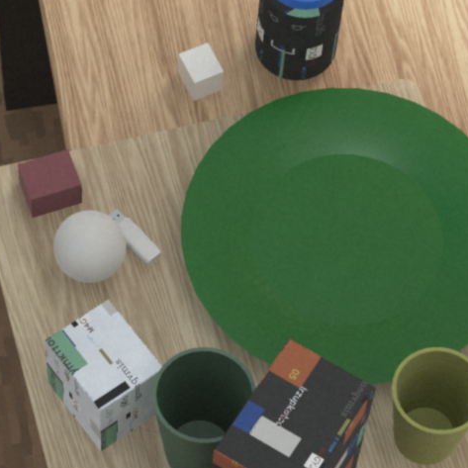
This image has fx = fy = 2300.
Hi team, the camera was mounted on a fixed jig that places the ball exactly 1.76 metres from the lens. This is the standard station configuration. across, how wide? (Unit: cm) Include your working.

Distance = 176.0 cm (given)
Endpoints: (53, 246), (125, 246)
Span in pixels = 125 - 53 = 72 px
Physical span = distance * span in pixels / focal length = 176.0 * 72 / 2300 = 5.5 cm
